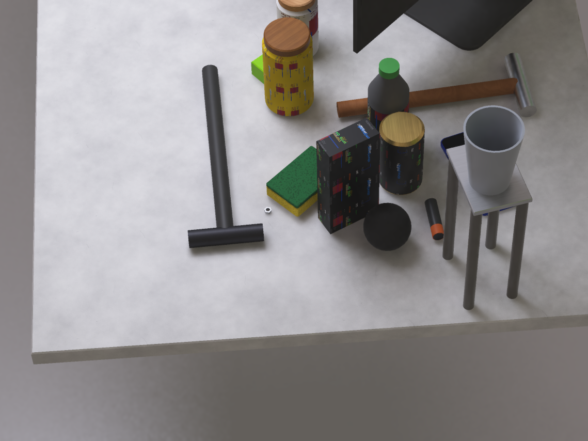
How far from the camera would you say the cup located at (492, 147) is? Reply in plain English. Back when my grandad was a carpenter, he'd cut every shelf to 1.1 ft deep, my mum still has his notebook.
The camera is 8.4 ft from the cup located at (492, 147).
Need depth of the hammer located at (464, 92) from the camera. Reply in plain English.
That's 9.7 ft.
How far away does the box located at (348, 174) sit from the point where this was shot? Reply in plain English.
About 9 ft from the camera.
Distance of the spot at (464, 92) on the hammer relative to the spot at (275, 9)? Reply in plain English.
Close to 1.2 ft.
